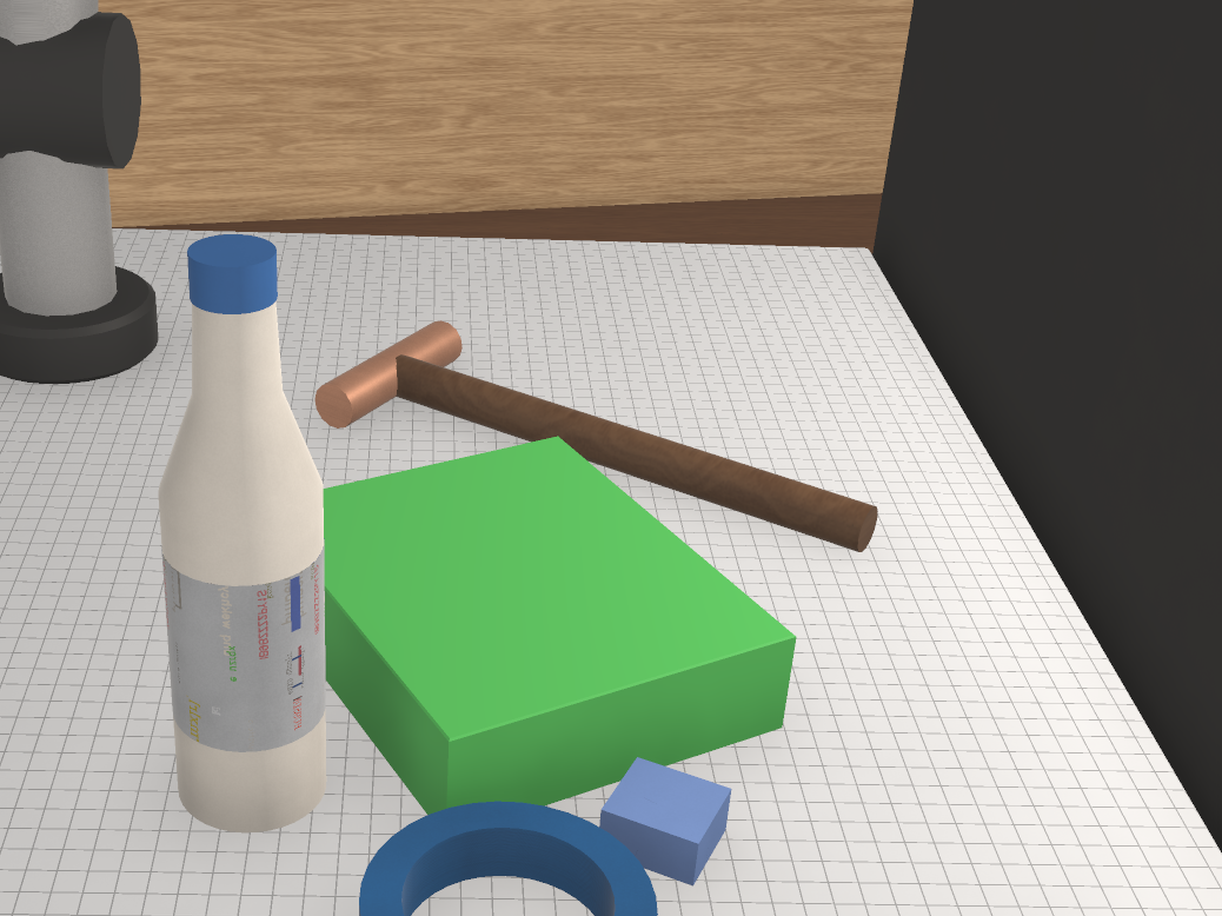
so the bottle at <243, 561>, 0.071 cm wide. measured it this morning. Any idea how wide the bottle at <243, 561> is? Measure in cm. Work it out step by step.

0.071 cm can't be right, so I'll go by the picture.
Distance ≈ 61.6 cm
Opposite edges: (161, 534), (323, 532)
Size in the image = √((323 − 161)² + (534 − 532)²) = 162 px
Focal length ≈ 1700 px
True size = distance × size in the image / focal length = 61.6 × 162 / 1700 = 5.9 cm
